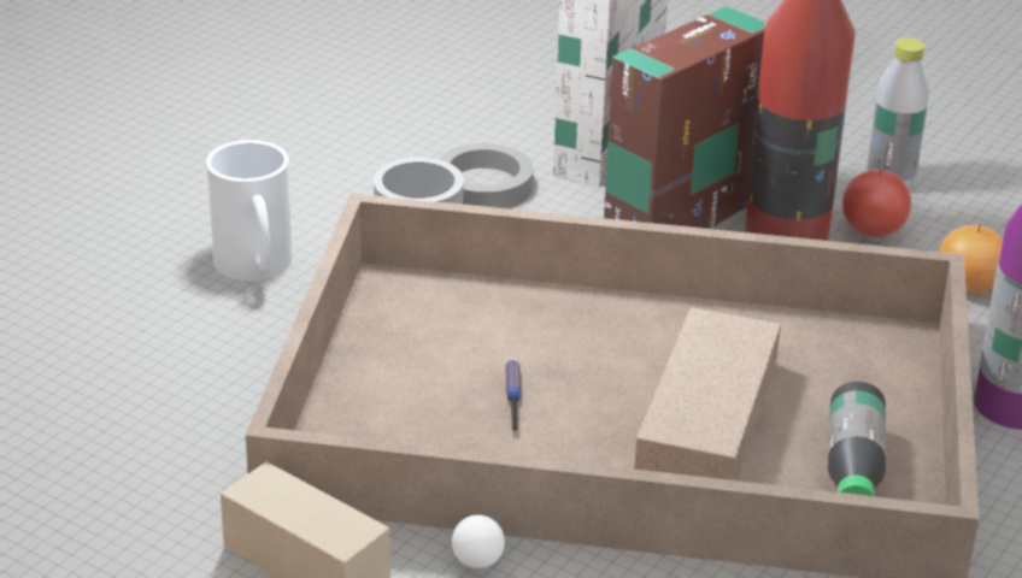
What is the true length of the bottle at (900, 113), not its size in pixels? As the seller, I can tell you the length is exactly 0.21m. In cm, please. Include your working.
True size ≈ 21.0 cm, as given
No estimate is needed, so the answer is 21.0 cm.
